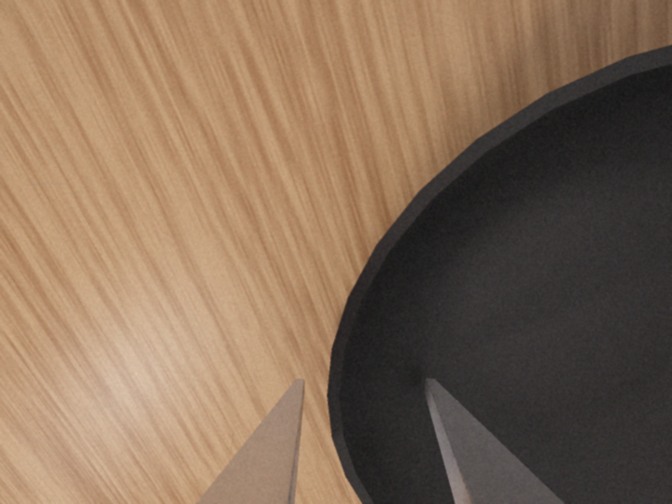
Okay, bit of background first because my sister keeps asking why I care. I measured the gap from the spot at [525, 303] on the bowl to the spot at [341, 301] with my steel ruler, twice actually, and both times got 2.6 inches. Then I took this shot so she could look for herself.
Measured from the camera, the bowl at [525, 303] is 5.6 inches away.
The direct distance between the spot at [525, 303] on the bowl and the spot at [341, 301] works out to 2.6 inches.
